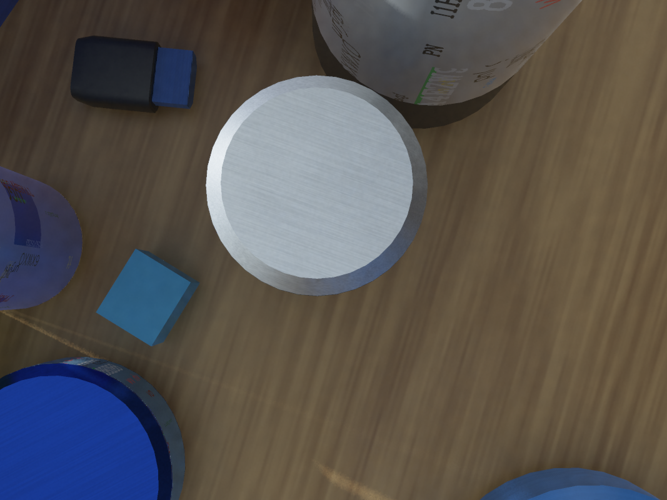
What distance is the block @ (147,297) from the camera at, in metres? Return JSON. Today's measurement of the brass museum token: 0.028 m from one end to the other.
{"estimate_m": 0.286}
